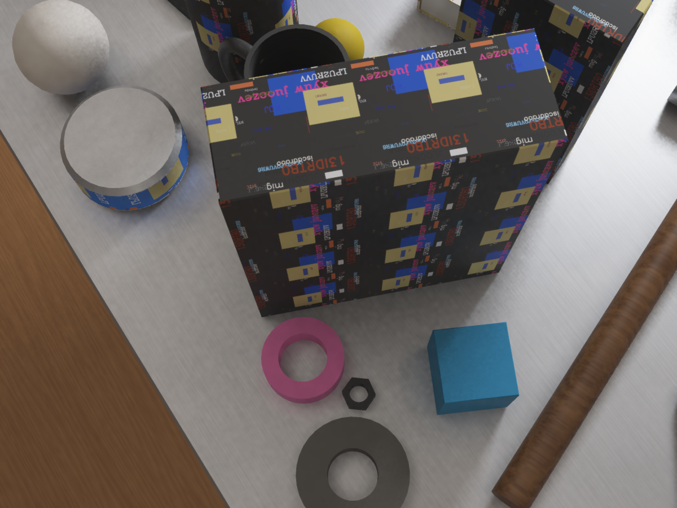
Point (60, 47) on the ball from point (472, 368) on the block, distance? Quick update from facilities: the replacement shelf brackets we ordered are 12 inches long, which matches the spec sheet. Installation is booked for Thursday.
Around 13.8 inches.

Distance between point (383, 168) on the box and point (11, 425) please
Around 43.6 inches, point to point.

